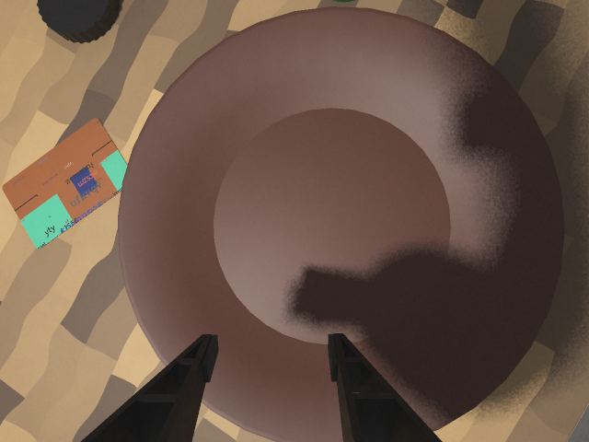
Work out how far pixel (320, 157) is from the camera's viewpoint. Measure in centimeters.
About 26.5 cm.
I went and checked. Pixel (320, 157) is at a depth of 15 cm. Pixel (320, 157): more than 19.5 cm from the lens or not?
No.
